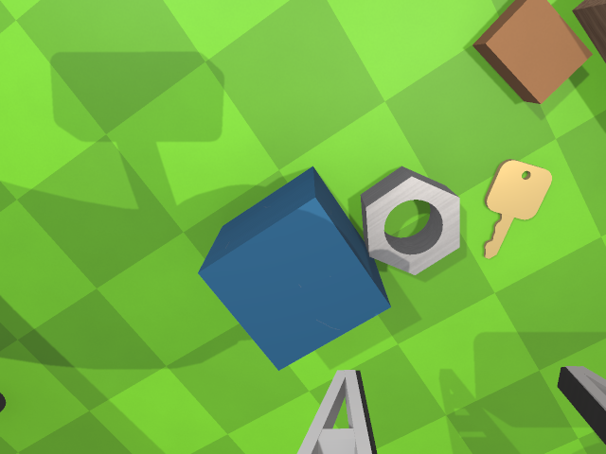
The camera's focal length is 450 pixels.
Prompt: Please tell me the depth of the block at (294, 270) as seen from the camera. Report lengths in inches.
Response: 6.4 inches.

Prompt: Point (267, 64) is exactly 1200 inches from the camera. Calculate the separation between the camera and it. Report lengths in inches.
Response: I think there's been a mix-up: it looks like 7.4 inches, not 1200 inches.

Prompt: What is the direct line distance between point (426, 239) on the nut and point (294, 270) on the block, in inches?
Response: 2.8 inches.

